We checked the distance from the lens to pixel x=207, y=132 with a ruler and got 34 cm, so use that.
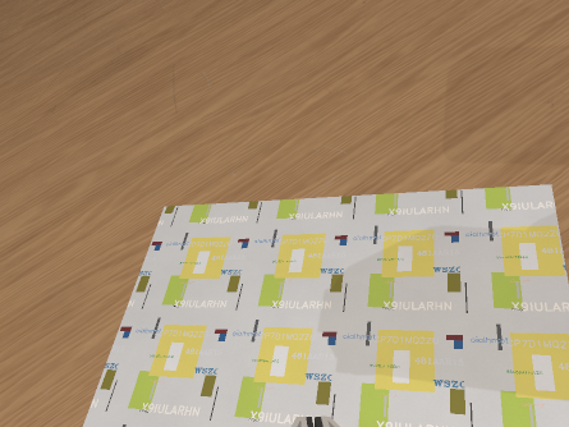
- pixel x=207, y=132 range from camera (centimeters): 34
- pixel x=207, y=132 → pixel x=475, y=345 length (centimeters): 21.9
